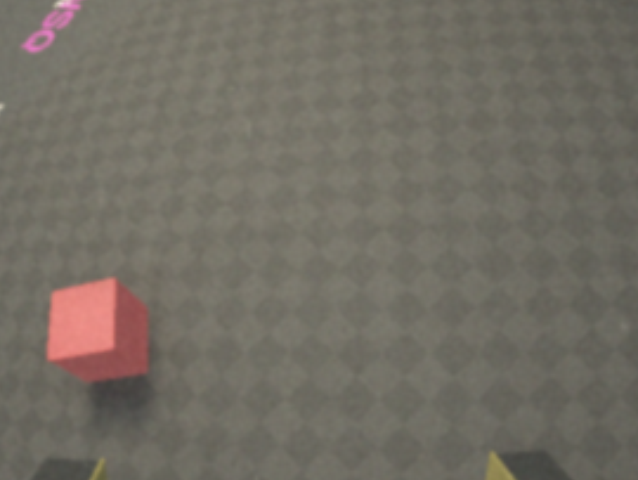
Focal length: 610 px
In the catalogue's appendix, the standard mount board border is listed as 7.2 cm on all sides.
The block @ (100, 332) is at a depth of 23.9 cm.
